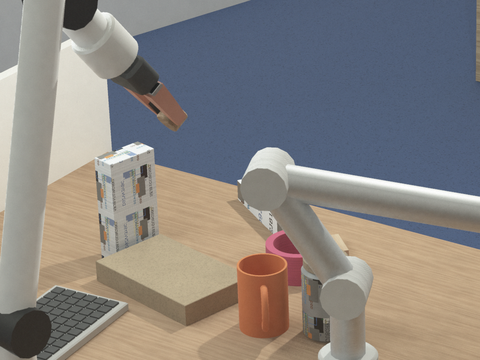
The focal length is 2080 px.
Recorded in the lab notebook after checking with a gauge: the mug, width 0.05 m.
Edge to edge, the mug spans 0.05 m.
